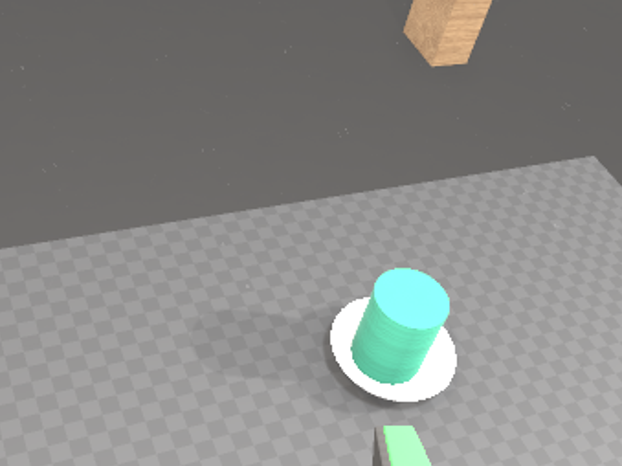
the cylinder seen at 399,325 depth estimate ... 45.7 cm
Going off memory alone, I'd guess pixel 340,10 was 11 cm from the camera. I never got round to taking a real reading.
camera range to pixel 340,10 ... 224.5 cm
